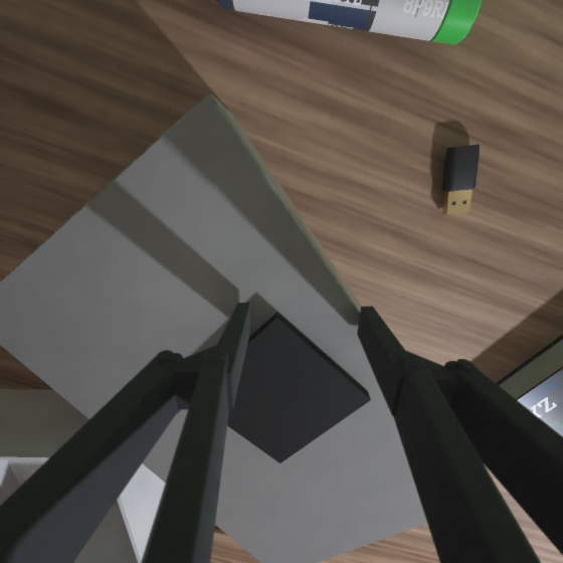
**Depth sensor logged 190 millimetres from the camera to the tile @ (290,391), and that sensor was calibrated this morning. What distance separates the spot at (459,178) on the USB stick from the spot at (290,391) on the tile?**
184 millimetres.

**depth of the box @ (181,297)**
177 millimetres.

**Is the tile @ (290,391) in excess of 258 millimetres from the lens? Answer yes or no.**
No.

